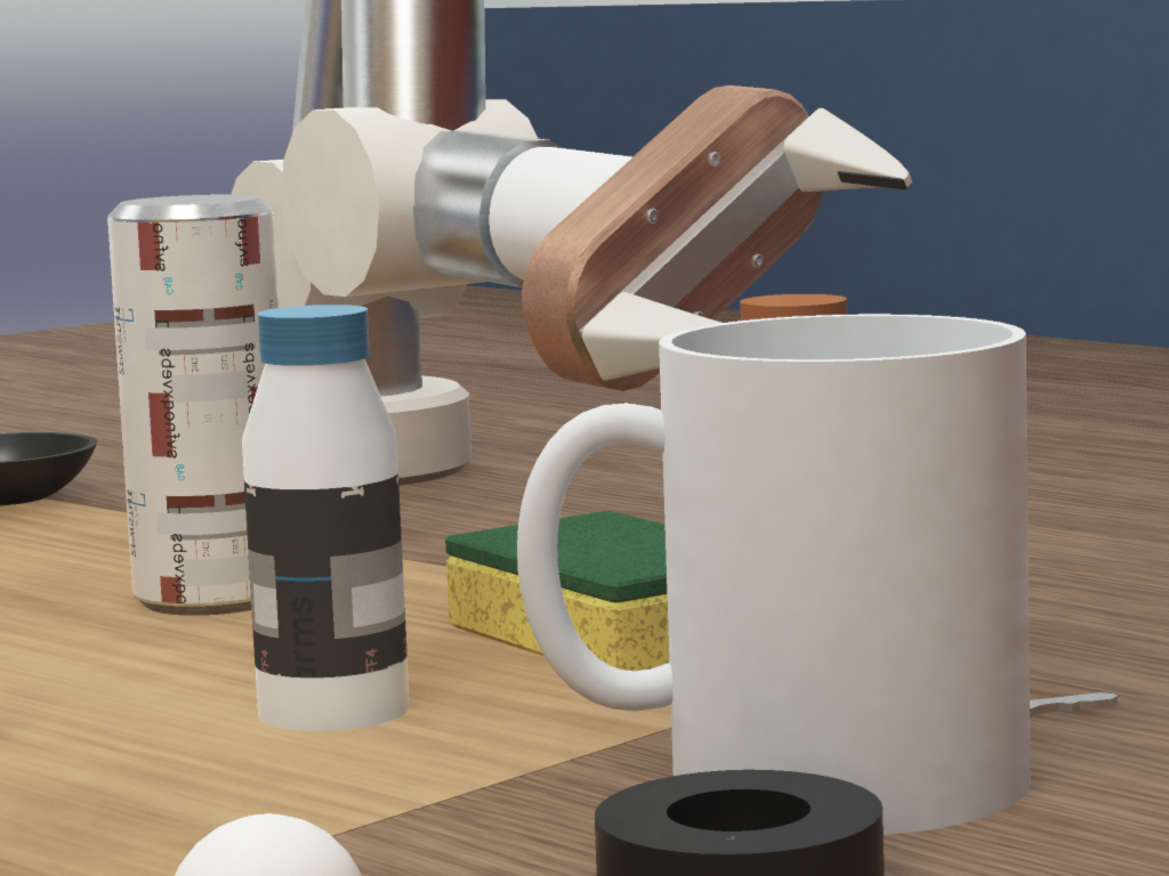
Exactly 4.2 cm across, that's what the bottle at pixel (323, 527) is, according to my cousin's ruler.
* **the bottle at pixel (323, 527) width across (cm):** 4.2
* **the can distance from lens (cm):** 90.8
